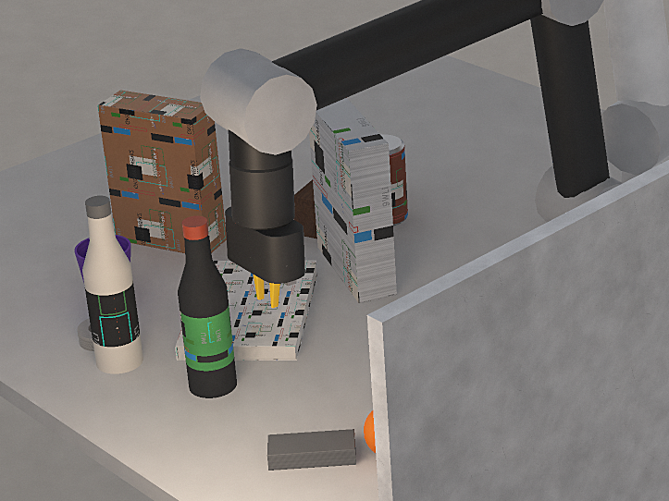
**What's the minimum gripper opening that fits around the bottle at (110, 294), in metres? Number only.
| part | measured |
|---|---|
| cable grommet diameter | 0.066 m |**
0.06

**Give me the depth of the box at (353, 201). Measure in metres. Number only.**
2.31

